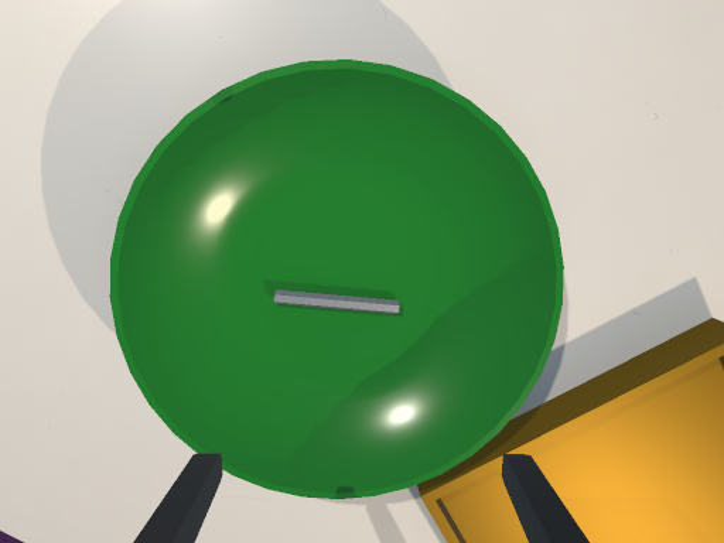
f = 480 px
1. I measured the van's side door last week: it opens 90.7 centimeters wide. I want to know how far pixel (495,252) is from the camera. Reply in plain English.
The range from the camera to pixel (495,252) is 20.6 centimeters.
